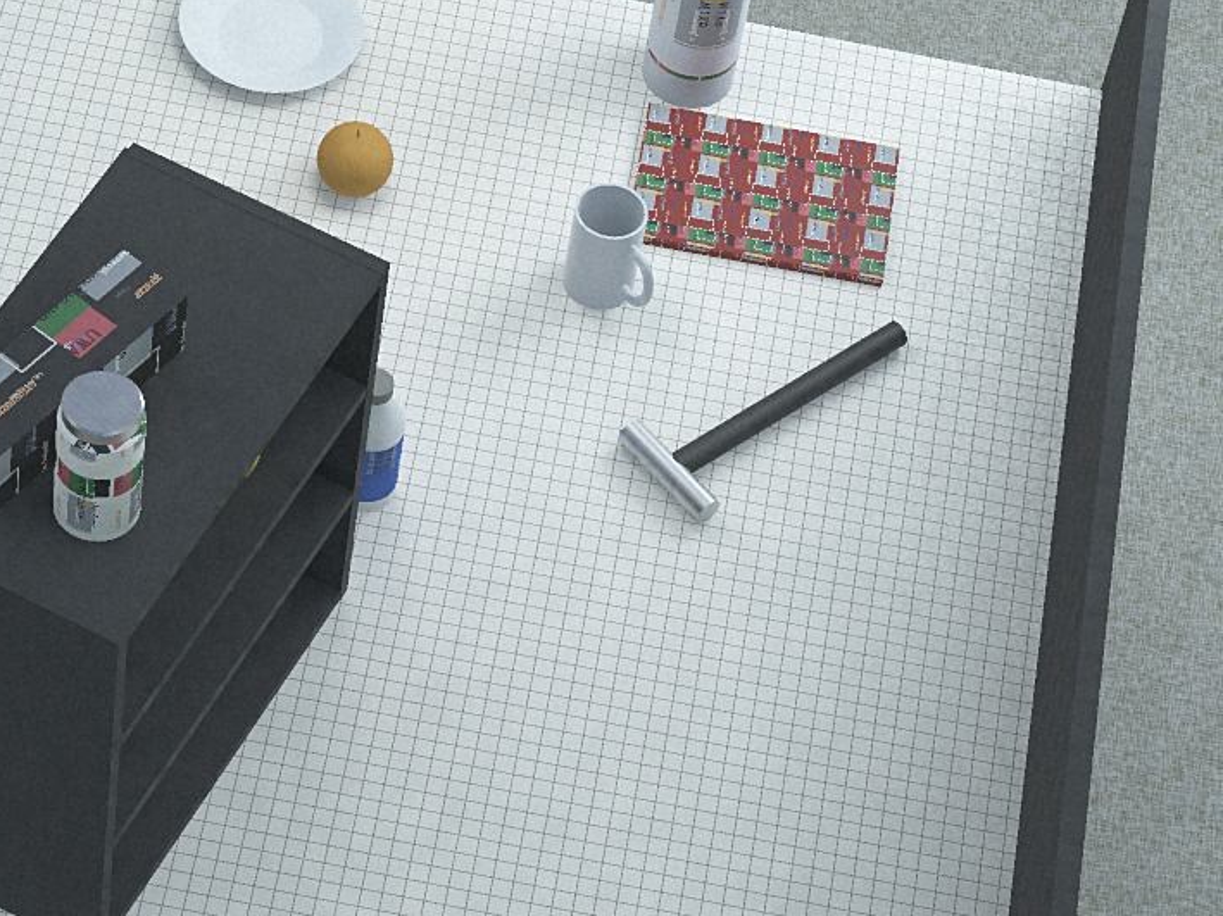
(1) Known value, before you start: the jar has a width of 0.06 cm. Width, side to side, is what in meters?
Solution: About 0.06 m, going by the photo. Is 0.06 cm a typo?
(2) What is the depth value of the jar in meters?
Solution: 3.45 m
